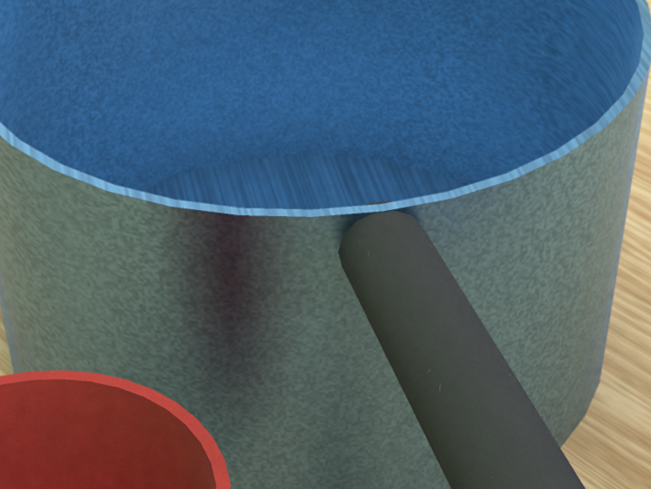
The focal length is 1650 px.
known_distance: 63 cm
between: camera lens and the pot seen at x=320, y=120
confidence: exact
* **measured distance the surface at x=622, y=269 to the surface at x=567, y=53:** 8 cm
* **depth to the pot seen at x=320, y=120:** 63 cm
